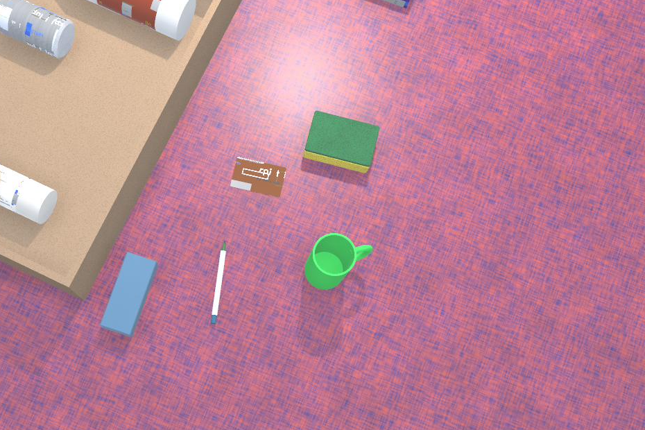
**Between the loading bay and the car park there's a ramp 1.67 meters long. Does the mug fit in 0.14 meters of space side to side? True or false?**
true

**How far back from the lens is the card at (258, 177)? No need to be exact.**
1.22 meters

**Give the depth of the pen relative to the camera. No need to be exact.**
1.18 meters

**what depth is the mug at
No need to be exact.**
1.19 meters

